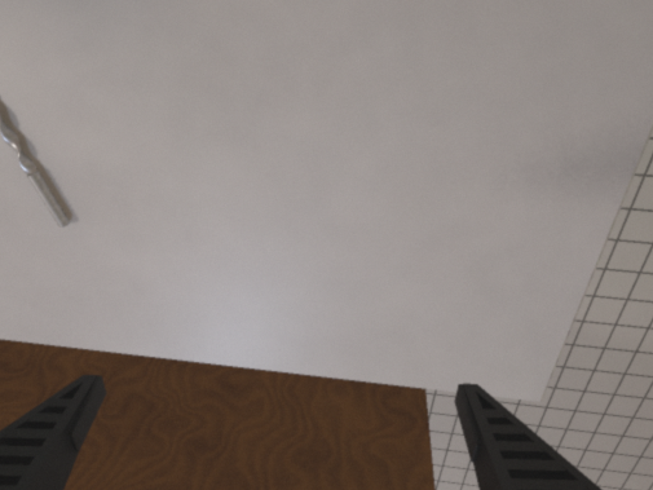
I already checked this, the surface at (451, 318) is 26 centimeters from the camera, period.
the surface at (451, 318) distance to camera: 26 centimeters
